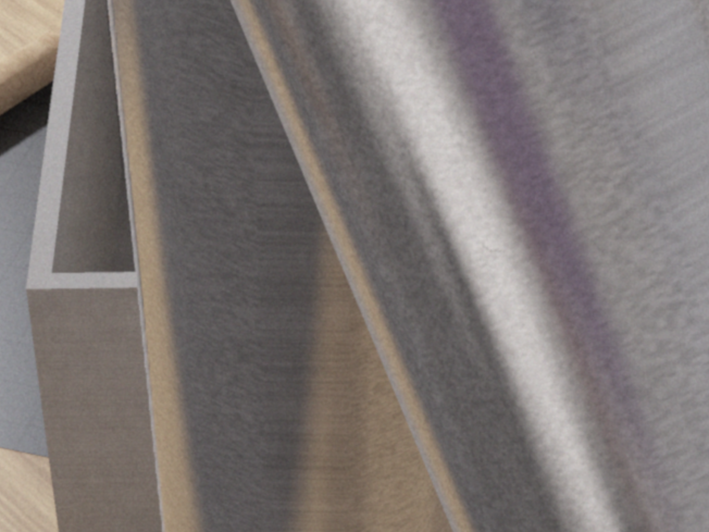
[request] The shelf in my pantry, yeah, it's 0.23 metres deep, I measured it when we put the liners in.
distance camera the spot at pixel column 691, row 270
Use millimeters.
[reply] 394mm.
